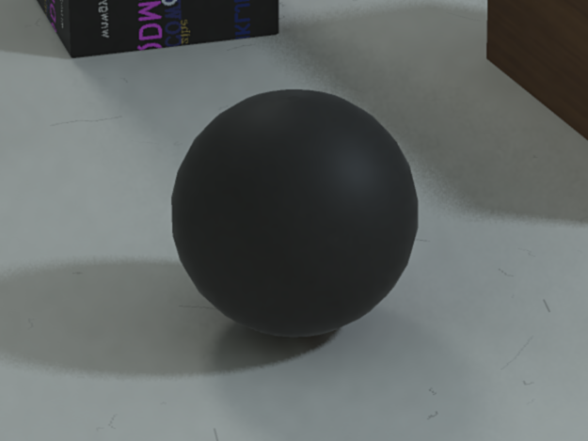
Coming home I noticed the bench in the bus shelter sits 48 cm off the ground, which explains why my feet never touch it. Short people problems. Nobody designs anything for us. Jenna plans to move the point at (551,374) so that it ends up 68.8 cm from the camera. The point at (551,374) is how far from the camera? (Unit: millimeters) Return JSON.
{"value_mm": 816}
